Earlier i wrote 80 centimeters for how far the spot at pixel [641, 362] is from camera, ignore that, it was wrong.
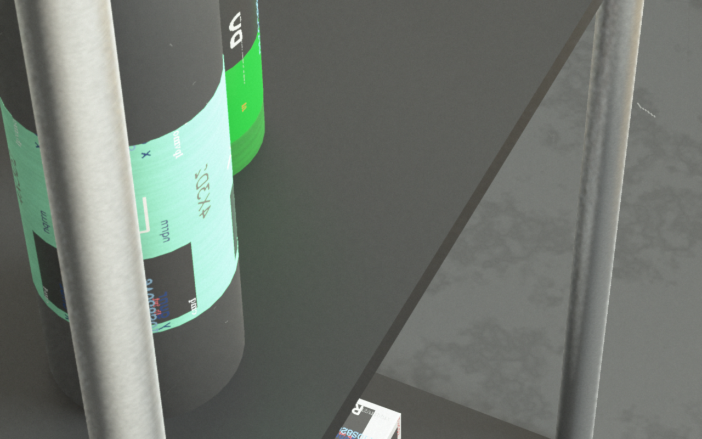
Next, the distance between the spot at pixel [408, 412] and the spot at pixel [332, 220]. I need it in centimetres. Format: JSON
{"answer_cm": 34.2}
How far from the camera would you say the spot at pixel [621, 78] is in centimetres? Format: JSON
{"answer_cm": 81.3}
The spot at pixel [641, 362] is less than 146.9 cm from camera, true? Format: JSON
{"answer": true}
